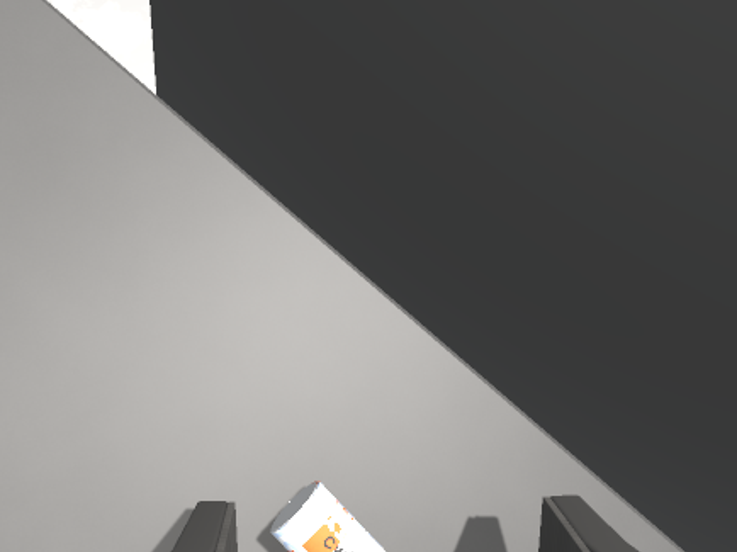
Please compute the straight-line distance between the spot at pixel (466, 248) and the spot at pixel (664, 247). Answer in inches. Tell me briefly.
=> 7.8 inches
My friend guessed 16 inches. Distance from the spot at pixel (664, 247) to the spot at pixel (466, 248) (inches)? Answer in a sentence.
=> I'd say 7.8 inches.
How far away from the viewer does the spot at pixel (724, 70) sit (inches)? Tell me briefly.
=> About 13.3 inches.
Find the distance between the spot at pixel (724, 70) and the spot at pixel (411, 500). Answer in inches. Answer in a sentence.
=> I'd say 11.7 inches.
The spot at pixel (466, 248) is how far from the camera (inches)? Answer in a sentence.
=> It's roughly 24.1 inches from the lens.
